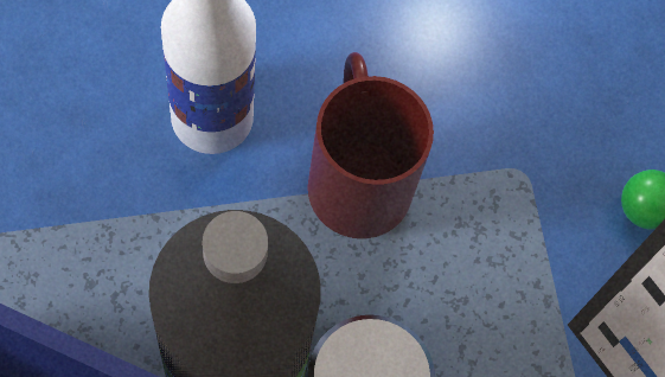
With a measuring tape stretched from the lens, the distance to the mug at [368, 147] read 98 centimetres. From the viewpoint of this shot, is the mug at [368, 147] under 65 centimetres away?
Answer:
Nope.
